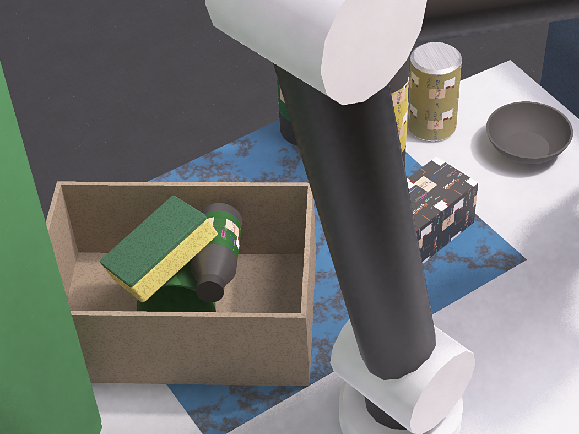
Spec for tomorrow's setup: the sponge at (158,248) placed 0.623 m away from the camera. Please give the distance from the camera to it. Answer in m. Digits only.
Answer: 1.244
